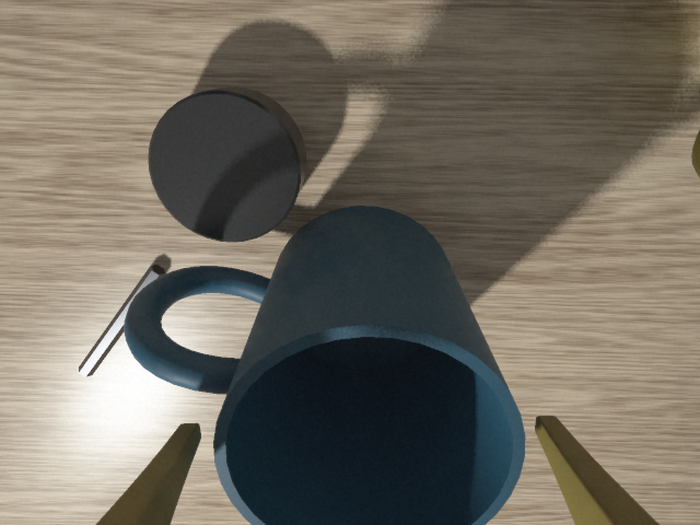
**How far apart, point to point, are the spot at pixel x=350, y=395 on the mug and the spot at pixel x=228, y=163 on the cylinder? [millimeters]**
103 mm.

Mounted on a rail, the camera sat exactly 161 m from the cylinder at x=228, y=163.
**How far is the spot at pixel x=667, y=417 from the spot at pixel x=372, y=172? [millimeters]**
184 mm.

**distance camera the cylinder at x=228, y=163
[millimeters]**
About 161 mm, going by the photo. Is 161 m a typo?

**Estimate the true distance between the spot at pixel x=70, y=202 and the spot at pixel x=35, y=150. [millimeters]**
22 mm.

